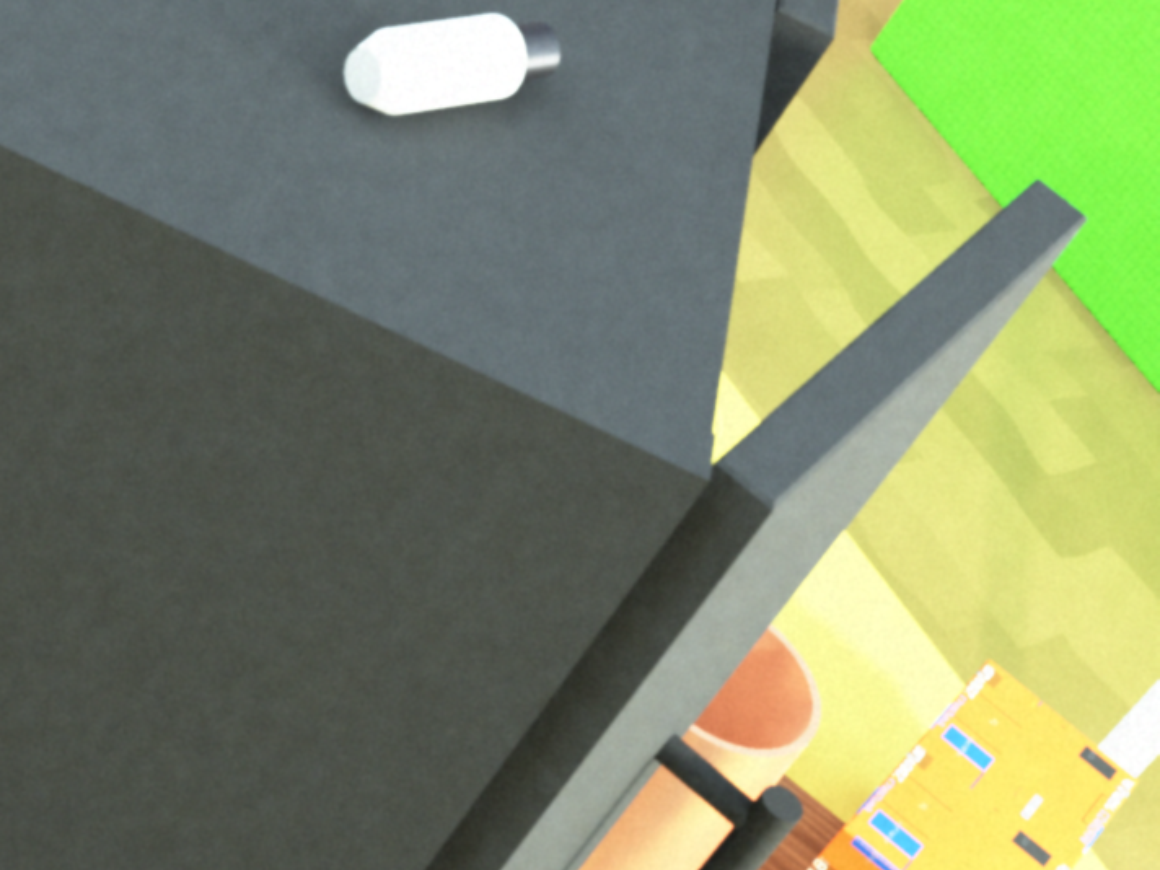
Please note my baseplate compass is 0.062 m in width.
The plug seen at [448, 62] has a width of 0.016 m.
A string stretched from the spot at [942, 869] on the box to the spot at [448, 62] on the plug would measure 0.562 m.
